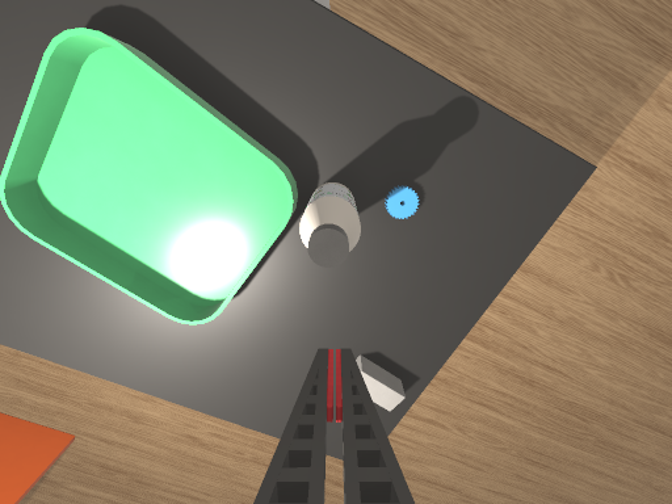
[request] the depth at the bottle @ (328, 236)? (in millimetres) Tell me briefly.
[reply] About 206 millimetres from the camera.
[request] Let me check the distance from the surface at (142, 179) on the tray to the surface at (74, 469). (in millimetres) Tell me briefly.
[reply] Around 2353 millimetres, point to point.
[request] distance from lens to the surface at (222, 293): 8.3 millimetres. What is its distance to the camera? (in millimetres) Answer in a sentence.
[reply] I think there's been a mix-up: it looks like 394 millimetres, not 8.3 millimetres.
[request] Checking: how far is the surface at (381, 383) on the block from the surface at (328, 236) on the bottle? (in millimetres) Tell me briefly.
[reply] 290 millimetres
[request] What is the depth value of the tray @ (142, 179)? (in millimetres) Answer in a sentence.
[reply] The tray @ (142, 179) sits about 341 millimetres away.
